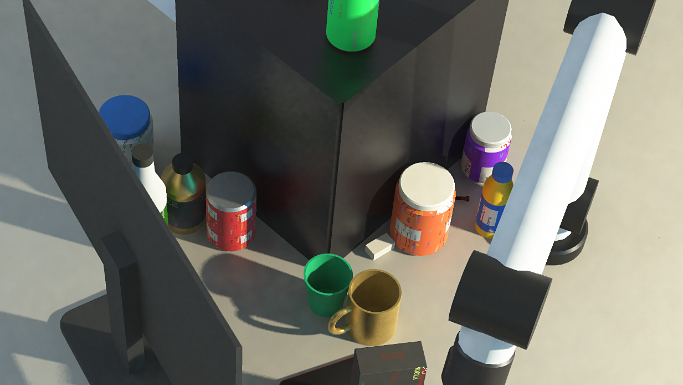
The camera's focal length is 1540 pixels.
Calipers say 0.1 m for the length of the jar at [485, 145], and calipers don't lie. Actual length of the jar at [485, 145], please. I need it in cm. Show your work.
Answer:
Actual size ≈ 10.0 cm, as given
No estimate is needed, so the answer is 10.0 cm.
